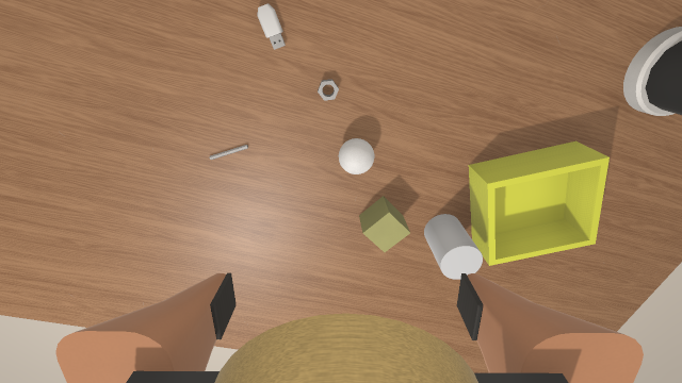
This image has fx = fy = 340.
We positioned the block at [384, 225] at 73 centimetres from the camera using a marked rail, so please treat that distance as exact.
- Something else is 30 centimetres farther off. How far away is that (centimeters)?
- 103 centimetres.
